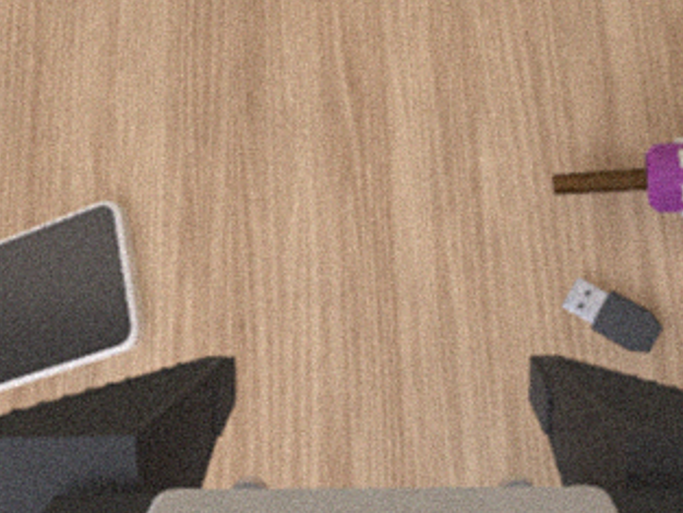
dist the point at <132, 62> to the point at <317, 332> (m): 0.16
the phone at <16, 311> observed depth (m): 0.33
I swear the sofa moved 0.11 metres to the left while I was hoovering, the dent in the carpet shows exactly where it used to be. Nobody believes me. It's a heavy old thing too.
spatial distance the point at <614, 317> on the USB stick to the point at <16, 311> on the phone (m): 0.27
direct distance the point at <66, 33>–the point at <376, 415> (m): 0.25
